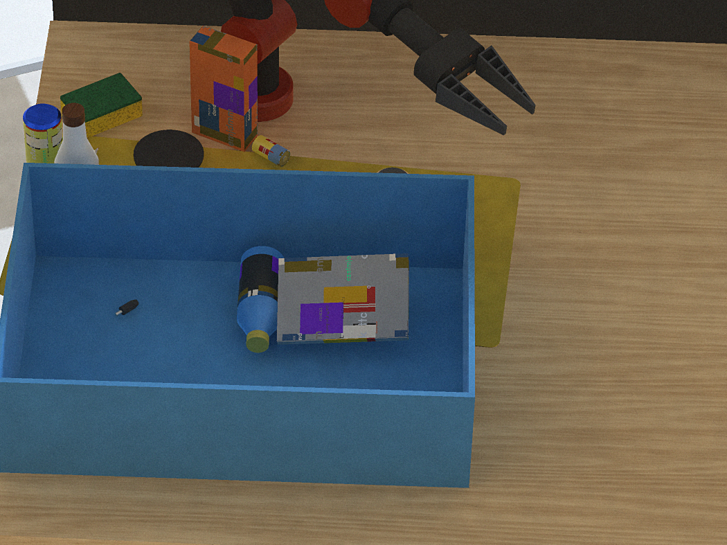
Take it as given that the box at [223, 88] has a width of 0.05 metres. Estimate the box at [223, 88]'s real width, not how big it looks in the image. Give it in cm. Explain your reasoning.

Actual size ≈ 5.0 cm, as given
There's nothing to calculate: the width is 5.0 cm.
